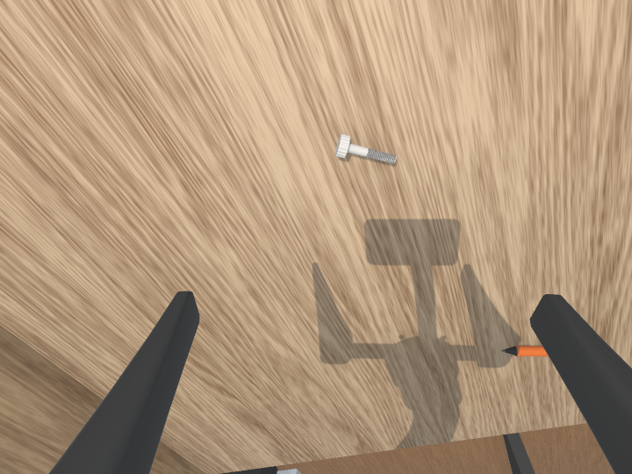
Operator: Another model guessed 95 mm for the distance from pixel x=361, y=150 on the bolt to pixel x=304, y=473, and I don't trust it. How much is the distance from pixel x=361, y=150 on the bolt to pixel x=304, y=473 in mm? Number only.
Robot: 2365
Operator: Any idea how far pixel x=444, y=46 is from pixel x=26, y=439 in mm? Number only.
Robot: 505
